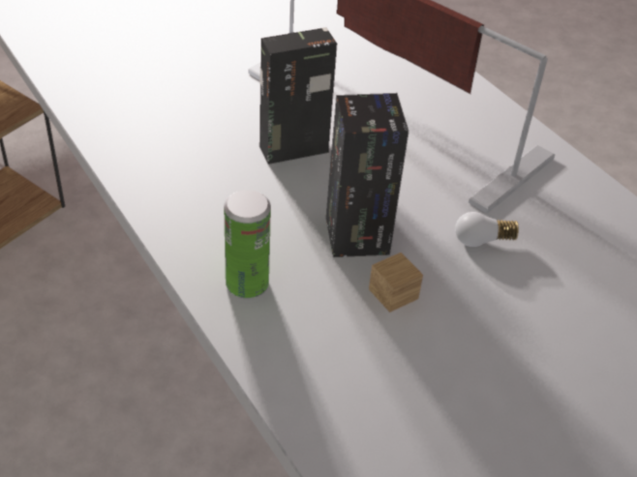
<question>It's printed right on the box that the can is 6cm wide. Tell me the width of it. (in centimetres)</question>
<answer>6 cm</answer>
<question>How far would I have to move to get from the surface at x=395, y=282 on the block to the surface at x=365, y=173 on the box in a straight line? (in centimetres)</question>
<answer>15.4 cm</answer>
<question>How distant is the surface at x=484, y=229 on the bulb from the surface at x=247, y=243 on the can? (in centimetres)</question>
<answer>36.9 cm</answer>
